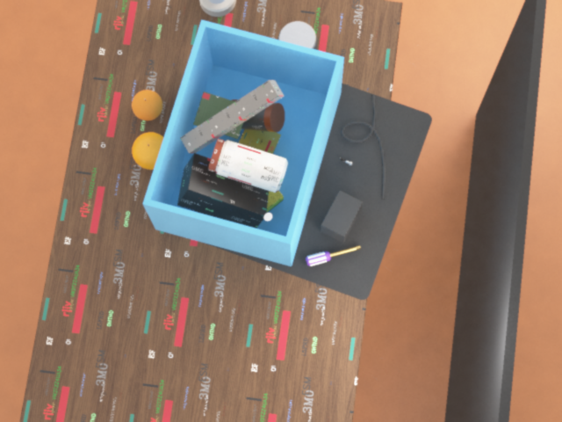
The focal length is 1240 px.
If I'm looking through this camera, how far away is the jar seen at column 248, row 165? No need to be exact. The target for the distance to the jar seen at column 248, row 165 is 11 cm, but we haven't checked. 247 cm
